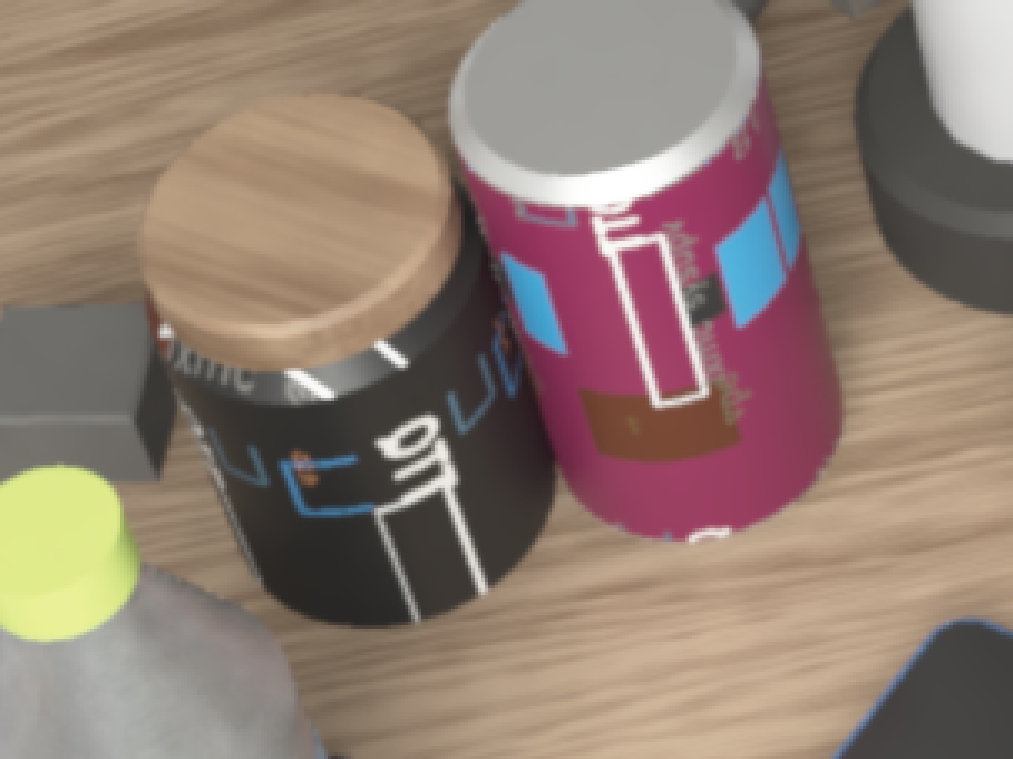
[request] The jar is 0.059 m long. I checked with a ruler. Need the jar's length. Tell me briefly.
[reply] The span of the jar along its longest direction is 0.059 m.
